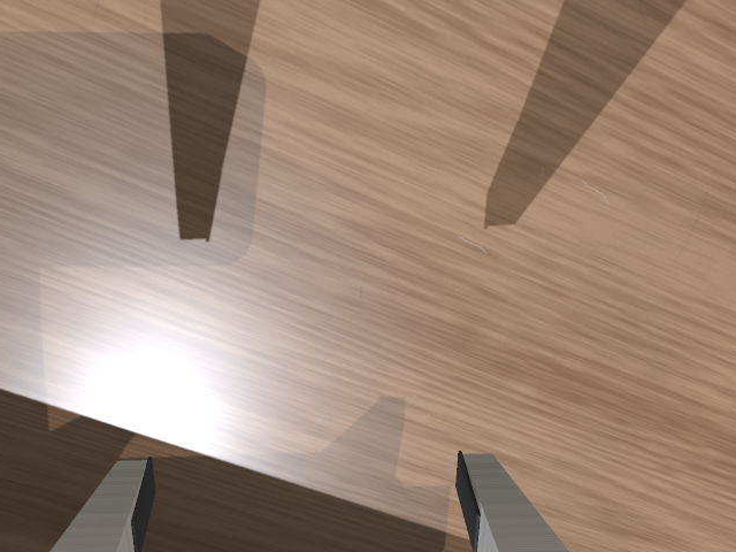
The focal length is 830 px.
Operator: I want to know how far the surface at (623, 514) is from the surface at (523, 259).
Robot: 3.1 in.
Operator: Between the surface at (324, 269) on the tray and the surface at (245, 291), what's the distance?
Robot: 0.7 in.
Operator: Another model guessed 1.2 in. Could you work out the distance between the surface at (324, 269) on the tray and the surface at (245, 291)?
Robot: 0.7 in.
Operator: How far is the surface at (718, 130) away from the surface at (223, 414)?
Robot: 4.7 in.
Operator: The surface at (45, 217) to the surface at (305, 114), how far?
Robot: 2.2 in.
